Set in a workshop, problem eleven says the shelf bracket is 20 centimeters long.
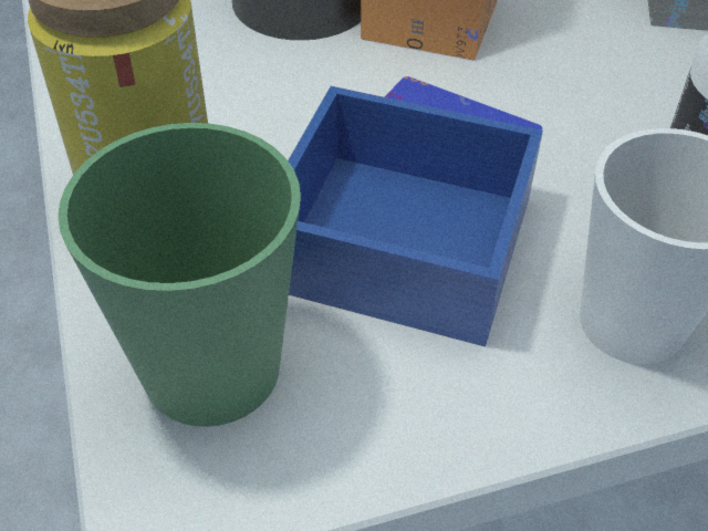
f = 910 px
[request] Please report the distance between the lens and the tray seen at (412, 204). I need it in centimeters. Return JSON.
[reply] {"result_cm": 44.7}
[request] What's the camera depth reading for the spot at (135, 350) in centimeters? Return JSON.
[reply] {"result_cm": 32.5}
